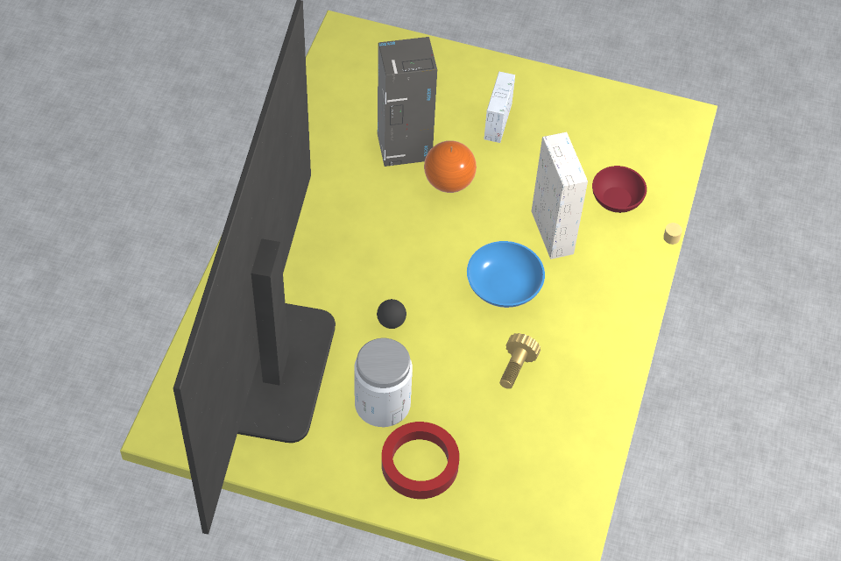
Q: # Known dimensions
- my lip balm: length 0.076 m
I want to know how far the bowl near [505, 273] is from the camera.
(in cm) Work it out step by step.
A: Actual size: about 11.4 cm
Edges: (467, 274), (544, 274)
Size in pixels = 544 - 467 = 77 px
Focal length: about 1540 px
Distance from the camera = focal length * actual size / size in pixels = 1540 * 11.4 / 77 = 228.0 cm
